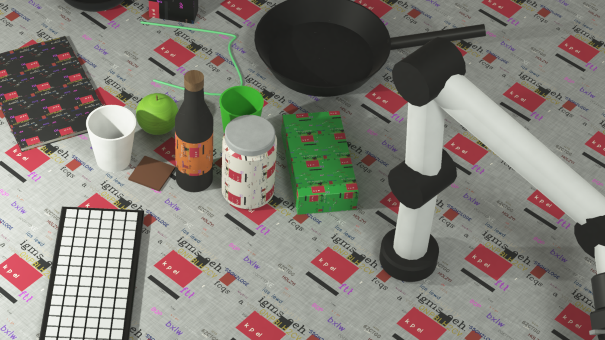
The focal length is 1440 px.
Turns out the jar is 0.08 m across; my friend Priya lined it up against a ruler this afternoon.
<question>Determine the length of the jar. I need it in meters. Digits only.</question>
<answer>0.15</answer>
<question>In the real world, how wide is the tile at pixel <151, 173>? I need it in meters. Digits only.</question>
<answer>0.05</answer>
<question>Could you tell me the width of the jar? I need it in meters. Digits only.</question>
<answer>0.08</answer>
